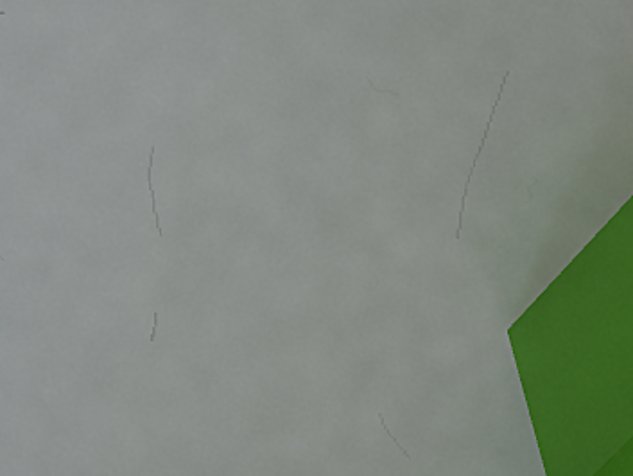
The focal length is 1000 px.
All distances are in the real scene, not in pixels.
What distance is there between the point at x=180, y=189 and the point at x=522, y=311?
about 7.1 cm
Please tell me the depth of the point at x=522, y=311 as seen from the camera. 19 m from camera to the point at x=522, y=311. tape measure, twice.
It looks closer to 19.4 cm, so I'd double-check that 19 m.
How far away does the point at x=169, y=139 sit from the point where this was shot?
about 19.4 cm
